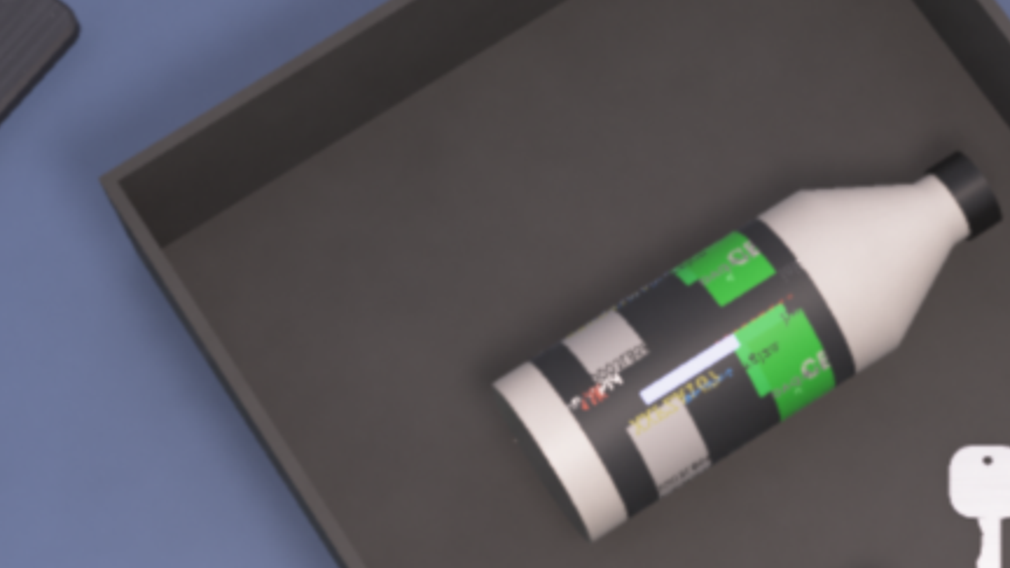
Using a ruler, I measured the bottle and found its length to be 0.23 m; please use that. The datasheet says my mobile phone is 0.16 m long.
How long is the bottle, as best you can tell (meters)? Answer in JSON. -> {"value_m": 0.23}
